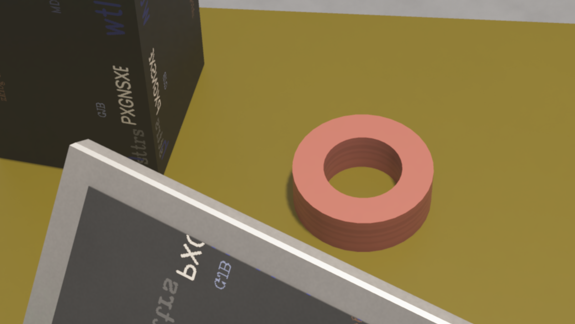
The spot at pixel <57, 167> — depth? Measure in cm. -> Roughly 62.6 centimetres.
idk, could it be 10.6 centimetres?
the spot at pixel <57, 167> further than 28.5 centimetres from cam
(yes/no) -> Yes
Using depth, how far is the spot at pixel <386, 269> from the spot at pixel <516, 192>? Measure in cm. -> Estimated: 6.7 centimetres.
